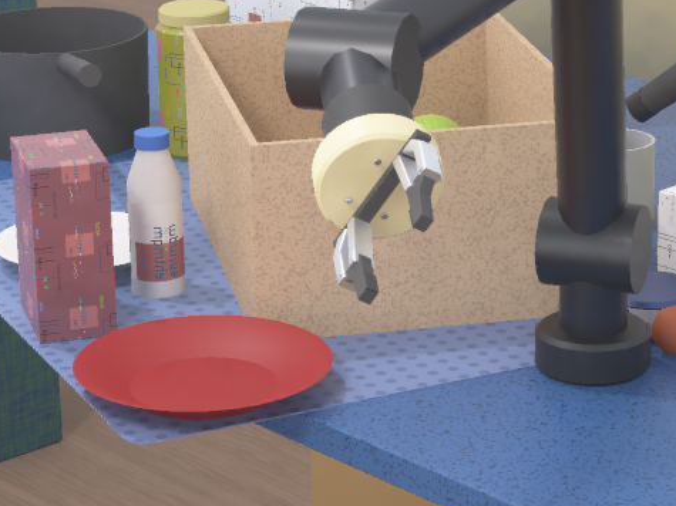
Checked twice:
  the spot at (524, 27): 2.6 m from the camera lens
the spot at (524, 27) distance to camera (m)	2.6
